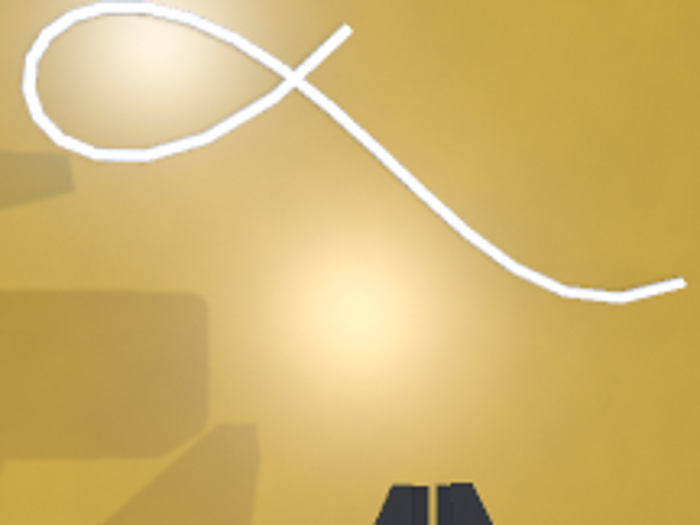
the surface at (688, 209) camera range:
342 mm
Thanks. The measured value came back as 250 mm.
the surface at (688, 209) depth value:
250 mm
